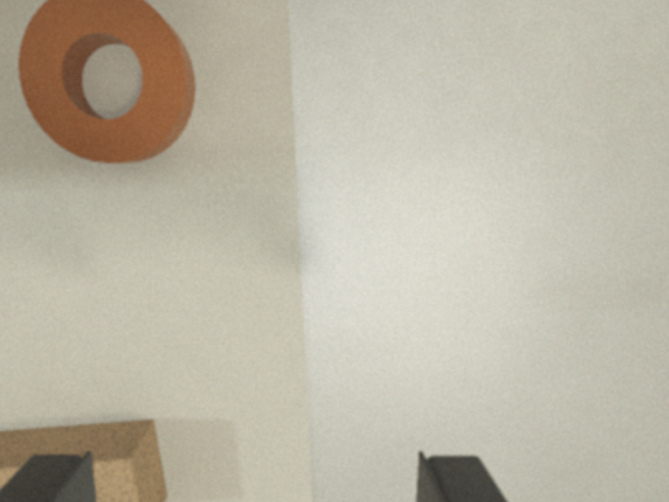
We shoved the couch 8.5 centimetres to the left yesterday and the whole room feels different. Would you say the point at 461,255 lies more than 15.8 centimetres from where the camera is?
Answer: Yes.
